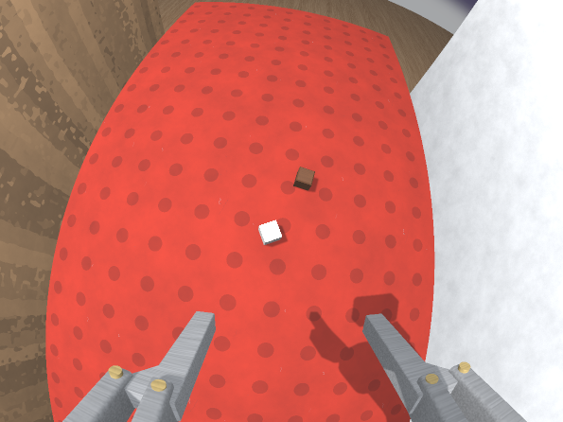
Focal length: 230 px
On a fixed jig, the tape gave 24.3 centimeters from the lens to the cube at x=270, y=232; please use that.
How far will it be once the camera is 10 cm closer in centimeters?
14.3 cm.
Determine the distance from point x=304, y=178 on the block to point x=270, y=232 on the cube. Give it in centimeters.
Around 7.5 cm.
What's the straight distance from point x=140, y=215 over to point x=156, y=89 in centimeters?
Around 21.4 cm.
